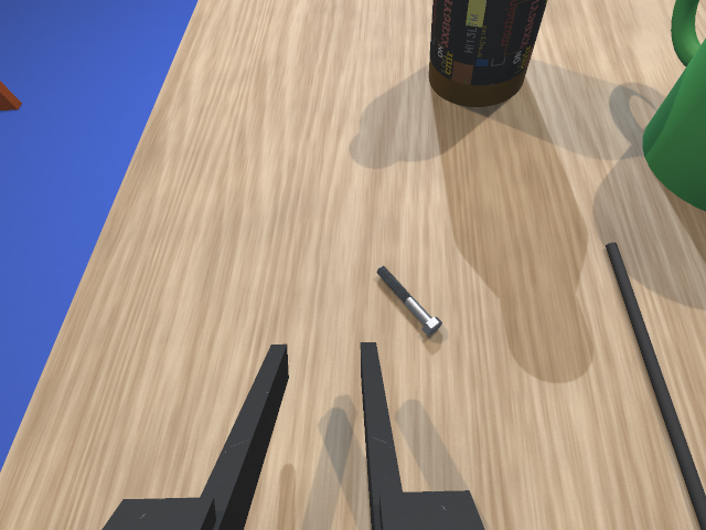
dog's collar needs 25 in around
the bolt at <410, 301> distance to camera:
7.2 in
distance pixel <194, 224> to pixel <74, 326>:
3 in
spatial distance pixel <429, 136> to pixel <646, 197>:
4.5 in
